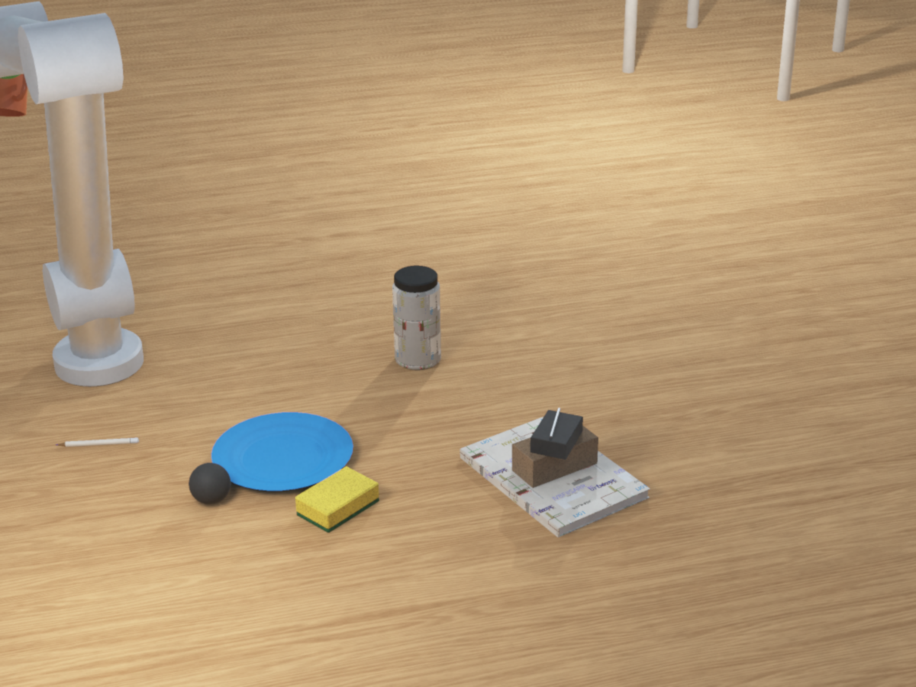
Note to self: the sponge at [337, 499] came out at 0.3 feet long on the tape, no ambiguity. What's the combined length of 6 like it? 1.8 feet.
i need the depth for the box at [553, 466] 5.9 feet.
